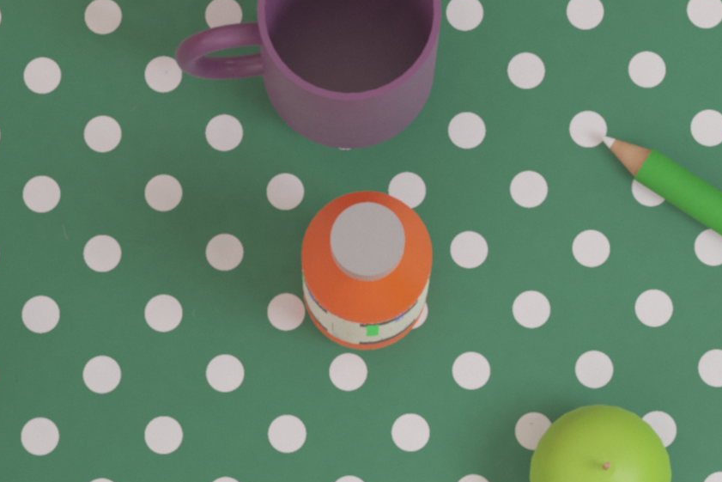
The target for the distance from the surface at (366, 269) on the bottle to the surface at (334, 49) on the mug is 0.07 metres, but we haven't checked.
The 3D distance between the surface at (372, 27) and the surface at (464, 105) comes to 0.05 metres.
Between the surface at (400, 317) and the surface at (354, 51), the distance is 0.14 metres.
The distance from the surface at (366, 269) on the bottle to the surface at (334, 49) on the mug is 0.16 metres.
